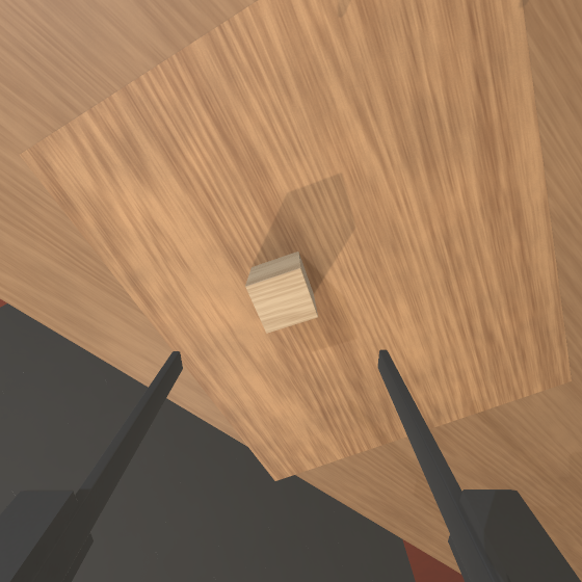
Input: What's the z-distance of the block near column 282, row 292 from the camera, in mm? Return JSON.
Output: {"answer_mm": 220}
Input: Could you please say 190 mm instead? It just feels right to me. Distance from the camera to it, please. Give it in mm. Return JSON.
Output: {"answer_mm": 220}
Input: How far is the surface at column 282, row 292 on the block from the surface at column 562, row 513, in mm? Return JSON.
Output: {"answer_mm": 523}
